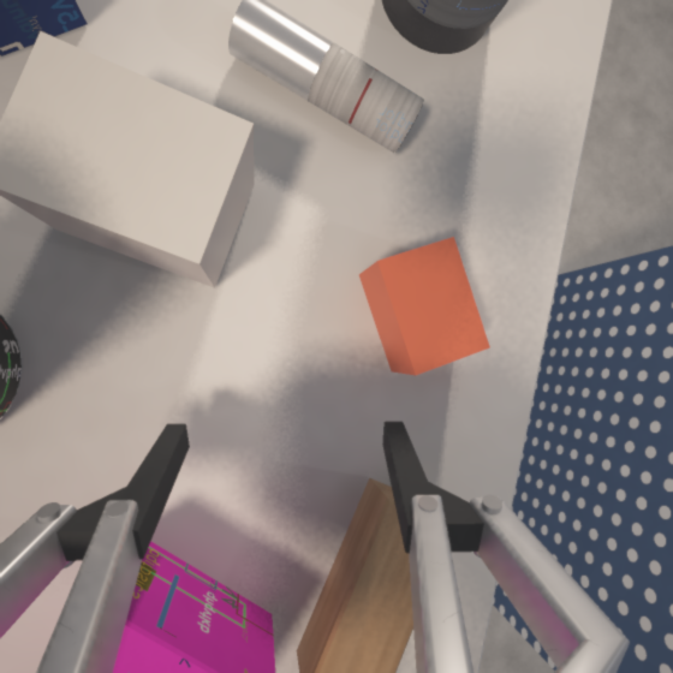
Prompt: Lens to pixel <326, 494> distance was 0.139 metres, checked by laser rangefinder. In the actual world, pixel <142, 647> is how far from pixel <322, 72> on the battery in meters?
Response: Measured point to point, pixel <322, 72> on the battery and pixel <142, 647> are 0.149 metres apart.

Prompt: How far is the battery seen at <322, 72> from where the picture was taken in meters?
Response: The camera is separated from the battery seen at <322, 72> by 0.127 metres.

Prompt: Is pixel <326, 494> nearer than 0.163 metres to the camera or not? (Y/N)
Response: Y.

